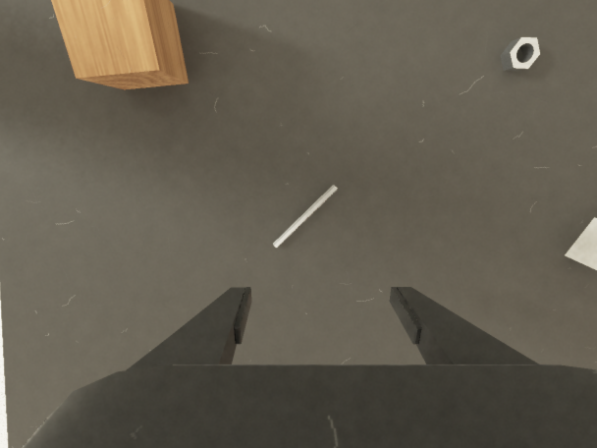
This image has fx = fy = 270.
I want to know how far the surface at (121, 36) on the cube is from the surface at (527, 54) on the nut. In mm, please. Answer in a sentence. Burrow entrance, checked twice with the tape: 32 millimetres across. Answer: From the surface at (121, 36) on the cube to the surface at (527, 54) on the nut it is 183 millimetres.
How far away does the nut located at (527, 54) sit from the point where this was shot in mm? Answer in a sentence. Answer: Along the camera's viewing axis, the nut located at (527, 54) is 136 millimetres out.
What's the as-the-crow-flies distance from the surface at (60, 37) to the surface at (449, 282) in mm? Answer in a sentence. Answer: Between the surface at (60, 37) and the surface at (449, 282), the distance is 255 millimetres.
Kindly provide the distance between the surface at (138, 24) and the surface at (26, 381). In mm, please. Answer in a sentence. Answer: The Euclidean distance from the surface at (138, 24) to the surface at (26, 381) measures 257 millimetres.
